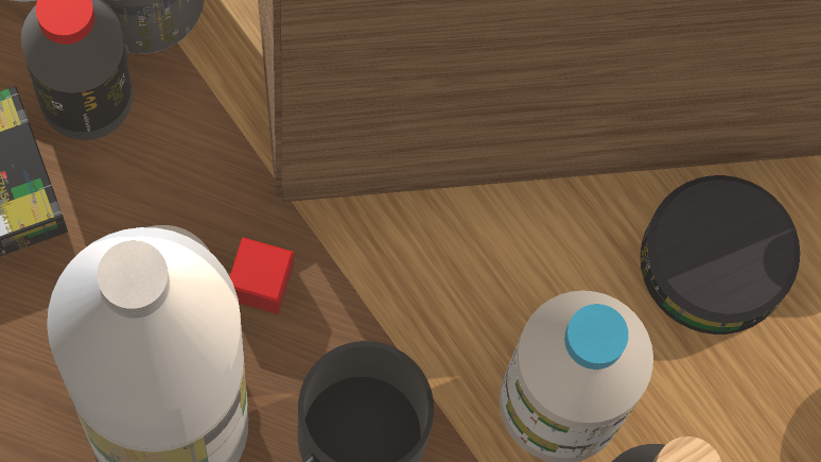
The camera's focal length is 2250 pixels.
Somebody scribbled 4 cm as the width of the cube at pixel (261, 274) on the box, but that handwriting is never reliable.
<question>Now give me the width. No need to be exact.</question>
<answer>3 cm</answer>
